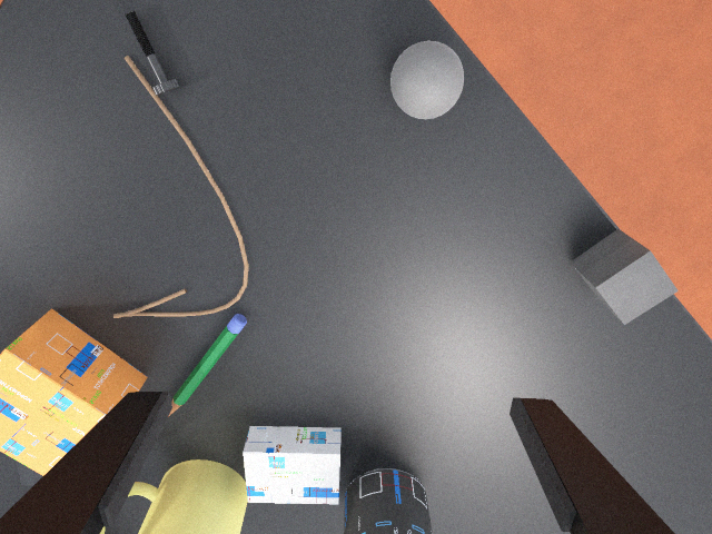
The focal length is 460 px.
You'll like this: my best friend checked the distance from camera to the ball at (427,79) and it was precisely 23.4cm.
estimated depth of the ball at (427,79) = 23.4cm
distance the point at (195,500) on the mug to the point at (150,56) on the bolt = 32.5cm
